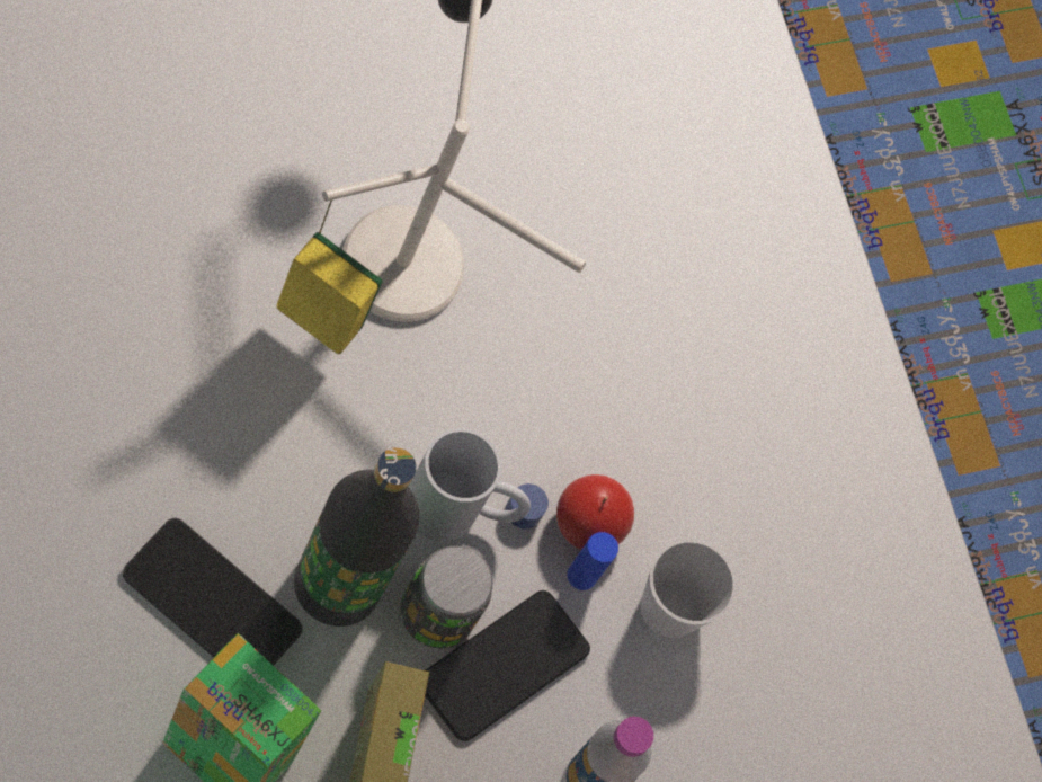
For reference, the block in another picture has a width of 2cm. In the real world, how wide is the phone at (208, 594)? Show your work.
Distance ≈ 262.5 cm
Edges: (185, 633), (239, 569)
Size in pixels = sqrt((239 - 185)^2 + (633 - 569)^2) = 84 px
Focal length ≈ 3110 px
Actual size = distance * size in pixels / focal length = 262.5 * 84 / 3110 = 7.1 cm
